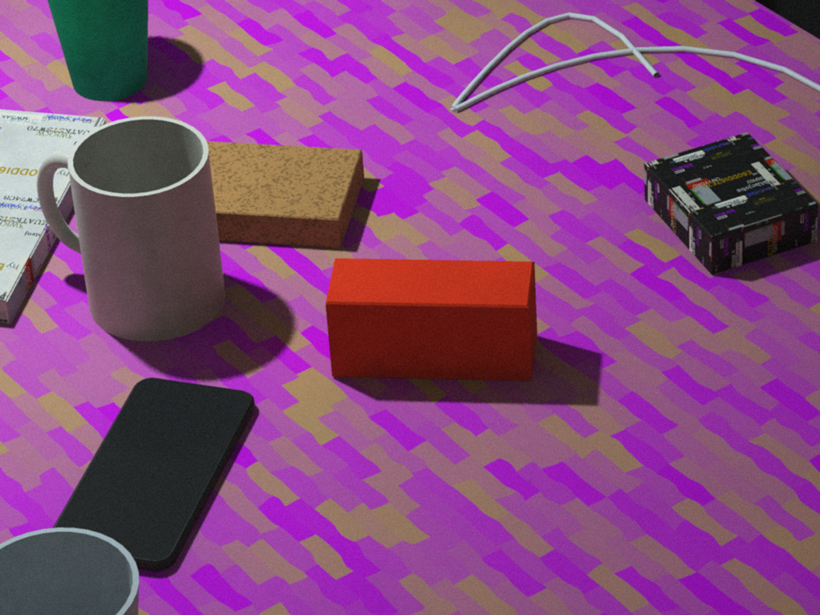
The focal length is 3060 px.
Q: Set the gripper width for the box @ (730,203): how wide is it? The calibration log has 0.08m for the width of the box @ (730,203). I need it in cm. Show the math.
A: Physical size ≈ 8.0 cm (your figure)
Answer: 8.0 cm
